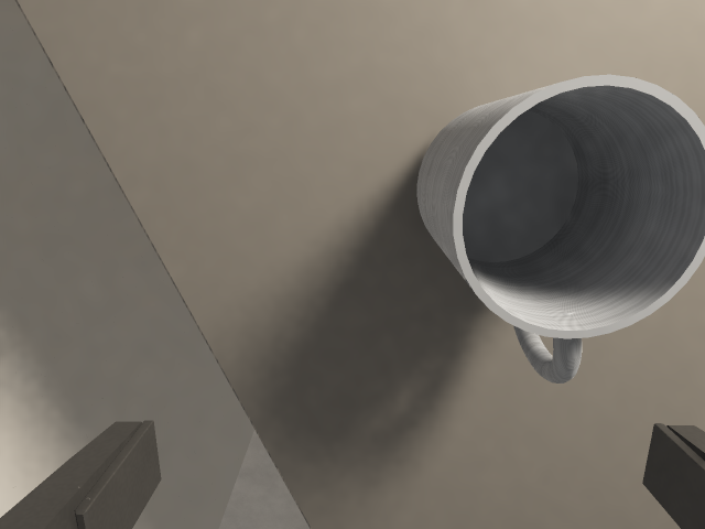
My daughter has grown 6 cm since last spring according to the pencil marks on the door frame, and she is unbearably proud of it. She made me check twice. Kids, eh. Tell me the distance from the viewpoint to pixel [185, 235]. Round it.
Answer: 24 cm
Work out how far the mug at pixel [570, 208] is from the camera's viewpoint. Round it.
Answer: 23 cm
